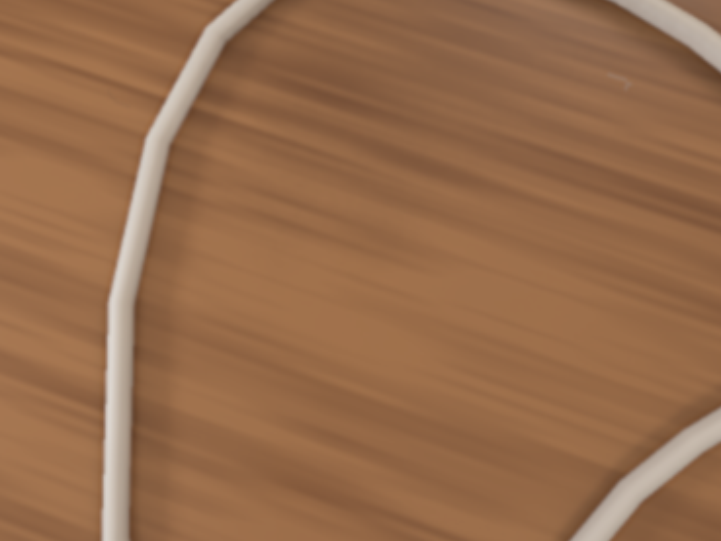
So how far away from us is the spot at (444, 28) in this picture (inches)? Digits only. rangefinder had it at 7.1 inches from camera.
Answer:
7.1
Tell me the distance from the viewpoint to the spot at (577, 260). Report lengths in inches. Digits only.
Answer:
7
